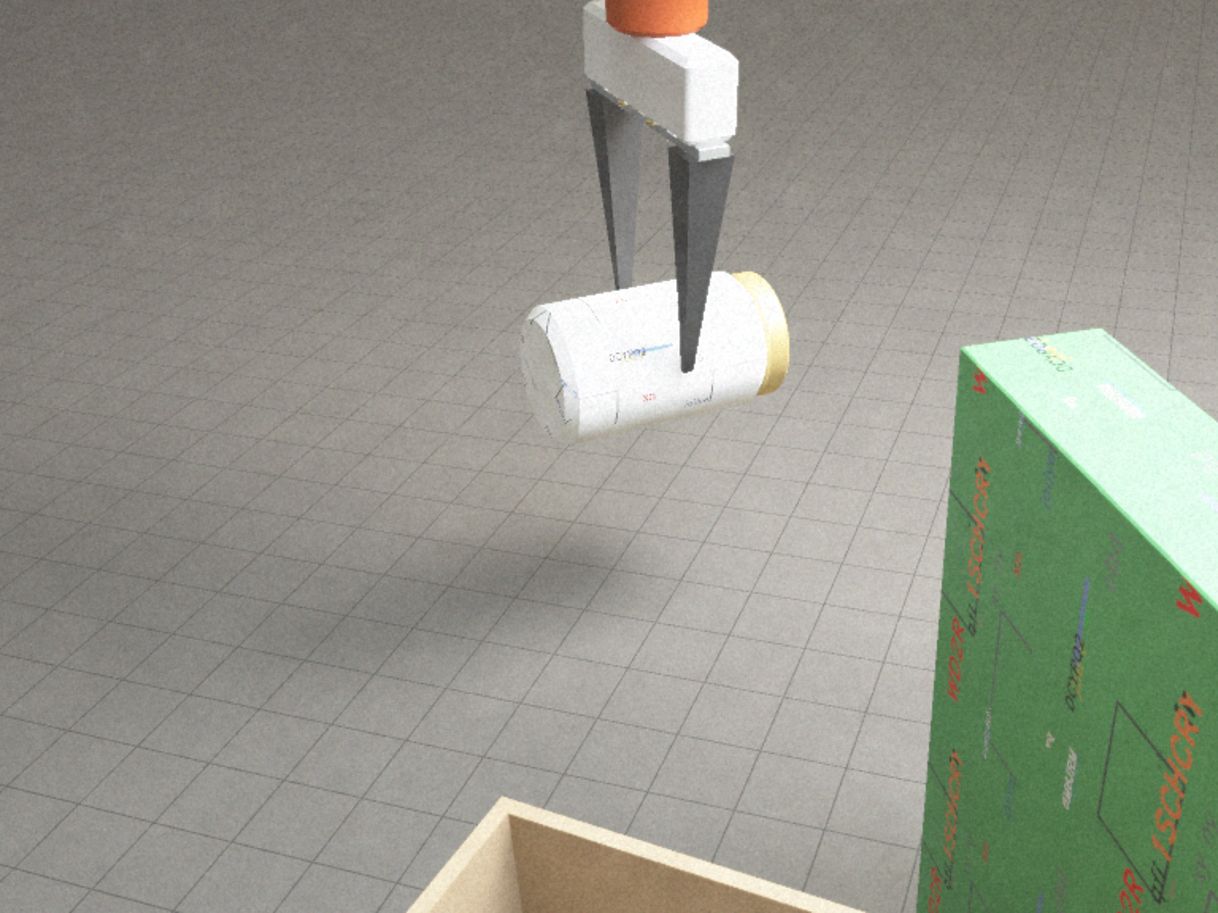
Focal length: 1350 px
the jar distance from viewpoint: 712 mm.
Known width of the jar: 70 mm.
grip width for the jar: 70 mm.
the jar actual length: 139 mm.
